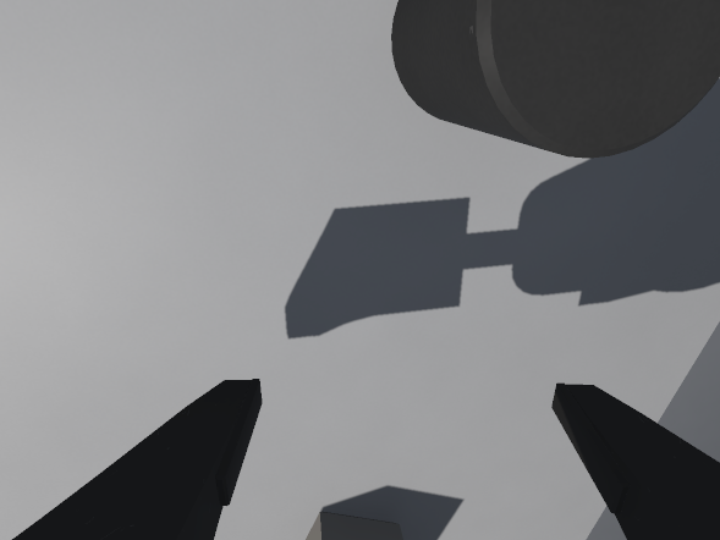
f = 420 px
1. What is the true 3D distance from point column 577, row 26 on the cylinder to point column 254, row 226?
About 8 centimetres
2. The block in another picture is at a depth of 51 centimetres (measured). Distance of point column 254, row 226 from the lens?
About 11 centimetres
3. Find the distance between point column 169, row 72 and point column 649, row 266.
About 14 centimetres
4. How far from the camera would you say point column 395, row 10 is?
About 9 centimetres
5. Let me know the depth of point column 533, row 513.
About 17 centimetres
